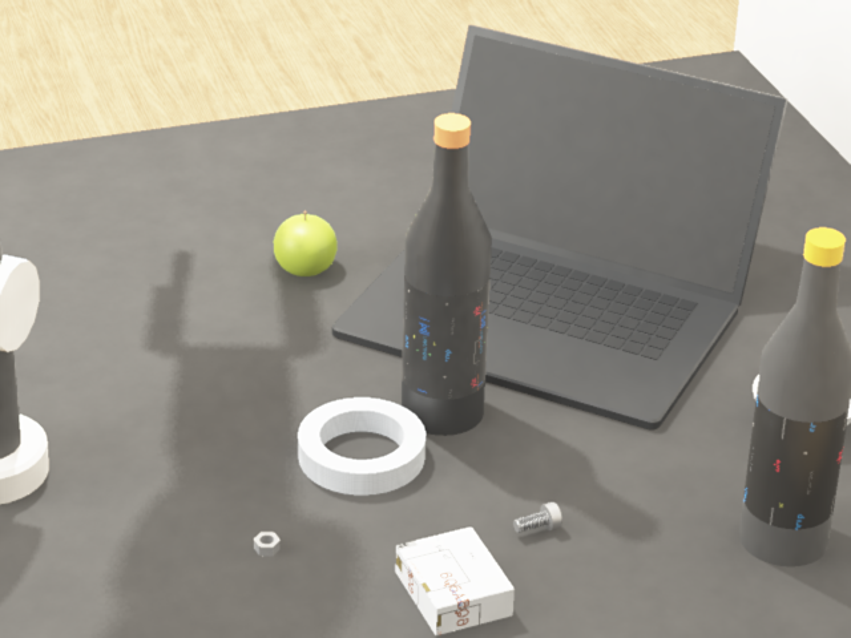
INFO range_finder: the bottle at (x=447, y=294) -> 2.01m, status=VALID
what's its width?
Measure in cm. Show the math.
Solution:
Depth ≈ 201.0 cm (from the question)
Edges: (404, 274), (489, 276)
Size in the image = √((489 - 404)² + (276 - 274)²) = 85 px
Focal length ≈ 2300 px
Actual size = depth · size in the image / focal length = 201.0 · 85 / 2300 = 7.4 cm
